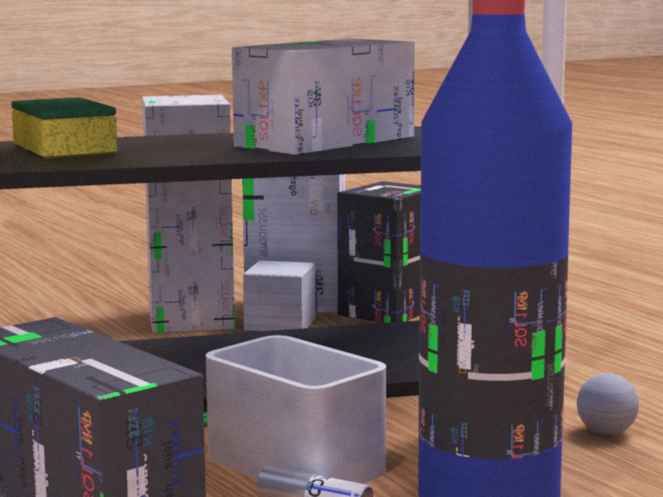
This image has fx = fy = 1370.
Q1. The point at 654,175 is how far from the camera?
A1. Roughly 2049mm.

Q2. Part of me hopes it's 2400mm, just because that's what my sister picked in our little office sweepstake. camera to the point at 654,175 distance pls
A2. Maybe 2049mm.

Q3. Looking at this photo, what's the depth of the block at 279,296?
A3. I'd say 1204mm.

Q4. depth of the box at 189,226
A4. 1197mm or so.

